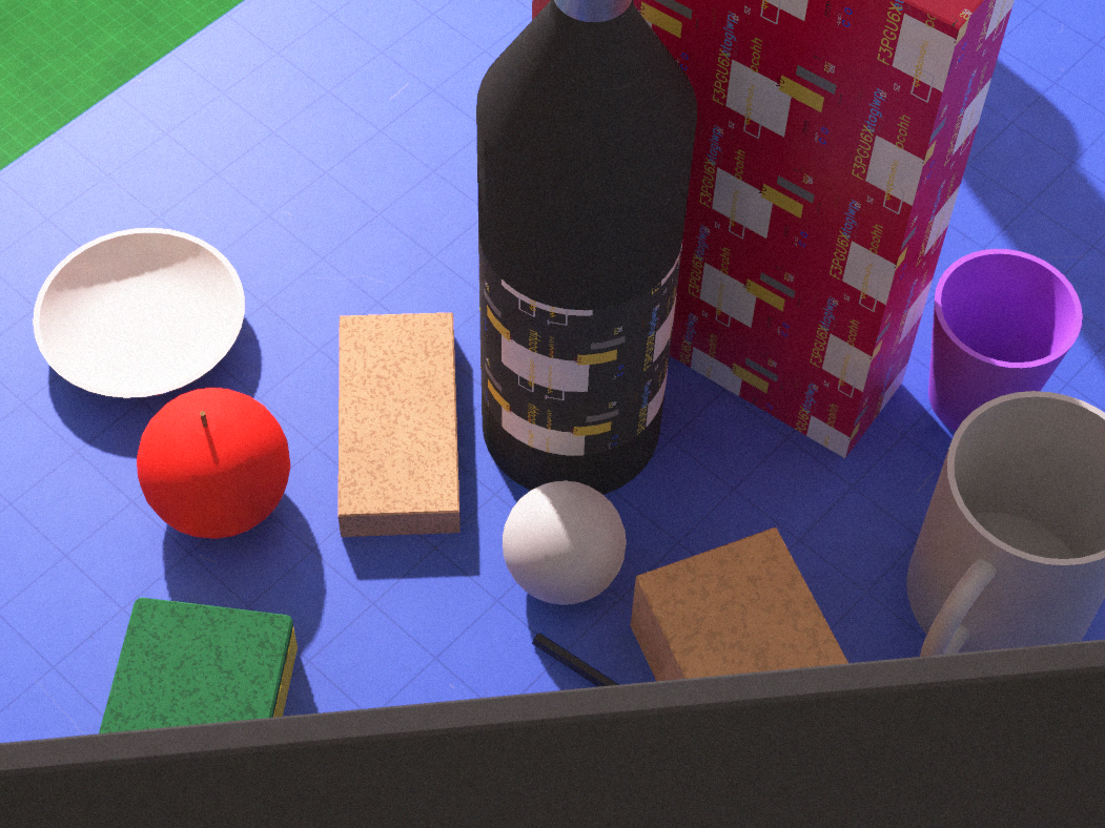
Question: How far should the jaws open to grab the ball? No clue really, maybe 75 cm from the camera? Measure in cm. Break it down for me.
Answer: Distance from the camera ~ 91.3 cm
Endpoints: (503, 543), (625, 543)
Span in the image = 625 - 503 = 122 px
Focal length ~ 2020 px
Actual span = distance from the camera * span in the image / focal length = 91.3 * 122 / 2020 = 5.5 cm
